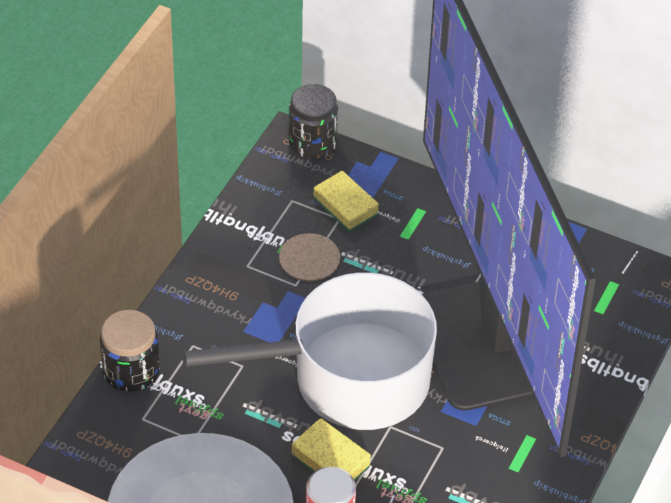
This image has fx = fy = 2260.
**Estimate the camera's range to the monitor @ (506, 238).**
3.08 meters

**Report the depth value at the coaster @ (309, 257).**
3.43 meters

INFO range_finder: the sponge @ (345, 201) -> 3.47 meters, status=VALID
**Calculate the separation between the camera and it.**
3.47 meters

